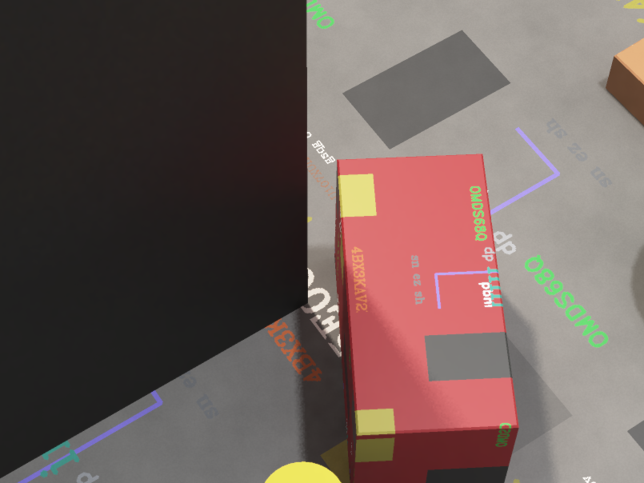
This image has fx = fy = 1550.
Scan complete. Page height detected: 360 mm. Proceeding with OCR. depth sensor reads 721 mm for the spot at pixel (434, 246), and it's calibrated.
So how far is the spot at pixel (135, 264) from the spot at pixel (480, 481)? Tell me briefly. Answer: Straight line: 190 mm.
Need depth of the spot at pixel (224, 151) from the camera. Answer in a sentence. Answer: It's 654 mm away.
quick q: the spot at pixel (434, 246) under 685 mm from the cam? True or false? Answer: False
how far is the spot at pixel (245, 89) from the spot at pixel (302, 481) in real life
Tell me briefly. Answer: 159 mm
